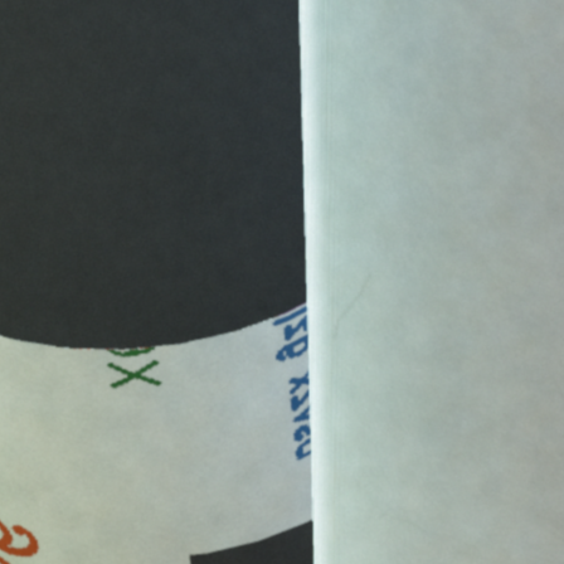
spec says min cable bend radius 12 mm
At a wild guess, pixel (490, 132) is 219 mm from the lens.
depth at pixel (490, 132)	201 mm
